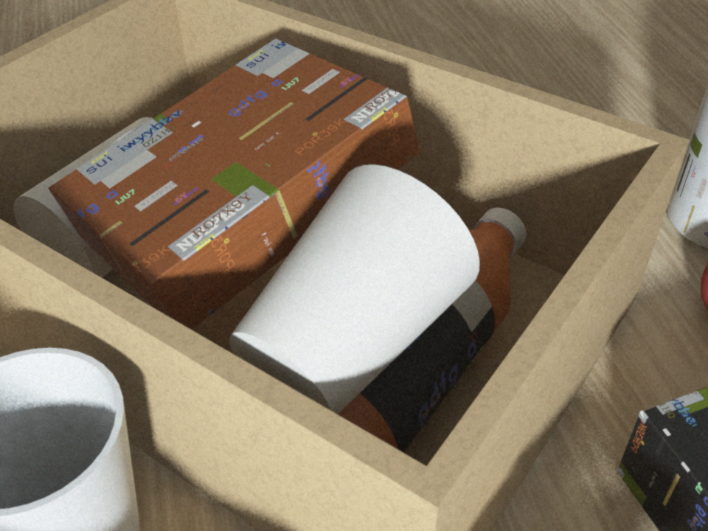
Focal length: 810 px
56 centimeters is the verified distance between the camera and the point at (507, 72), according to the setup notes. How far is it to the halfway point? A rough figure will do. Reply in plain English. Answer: It works out to 28 centimeters.
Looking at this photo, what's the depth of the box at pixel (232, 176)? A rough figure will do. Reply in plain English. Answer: That's 33 centimeters.
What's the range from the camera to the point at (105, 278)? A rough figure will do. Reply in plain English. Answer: Depth: 42 centimeters.
